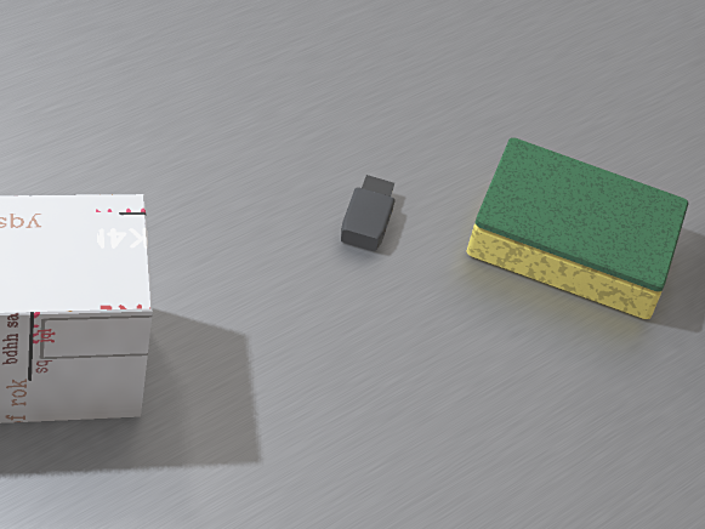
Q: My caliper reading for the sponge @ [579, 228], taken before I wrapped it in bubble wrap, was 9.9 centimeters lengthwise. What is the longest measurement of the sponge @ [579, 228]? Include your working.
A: Real span = 9.9 cm (as stated)
No estimate is needed, so the answer is 9.9 cm.
